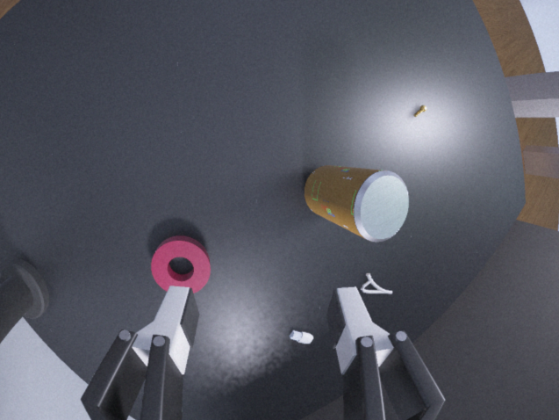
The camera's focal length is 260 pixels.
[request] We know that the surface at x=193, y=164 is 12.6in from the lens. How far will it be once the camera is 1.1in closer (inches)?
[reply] 11.5
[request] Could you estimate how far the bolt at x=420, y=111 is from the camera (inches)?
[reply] 15.7
